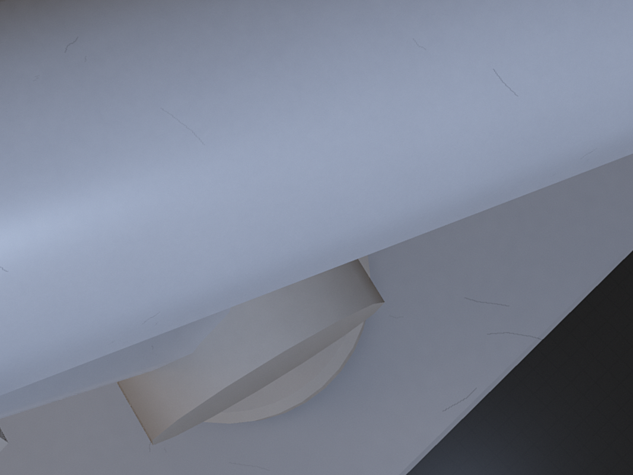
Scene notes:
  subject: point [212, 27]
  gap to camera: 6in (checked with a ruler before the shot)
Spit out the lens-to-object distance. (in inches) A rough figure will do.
6in, going by the figure you gave.
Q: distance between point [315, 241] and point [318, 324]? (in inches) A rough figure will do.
I get 5in.
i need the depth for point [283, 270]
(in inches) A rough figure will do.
7in from the camera.
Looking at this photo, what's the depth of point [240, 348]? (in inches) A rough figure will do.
The depth is 11in.
